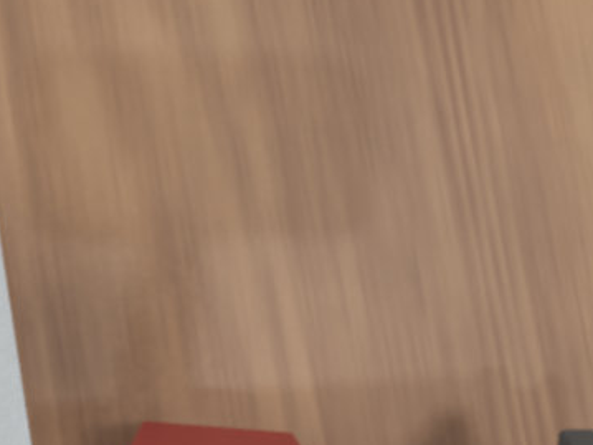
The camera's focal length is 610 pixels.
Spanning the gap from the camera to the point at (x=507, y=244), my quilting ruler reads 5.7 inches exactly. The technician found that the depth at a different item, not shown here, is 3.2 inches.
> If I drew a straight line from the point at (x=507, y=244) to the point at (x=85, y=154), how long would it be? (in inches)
3.9 inches
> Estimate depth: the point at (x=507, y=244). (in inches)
5.7 inches
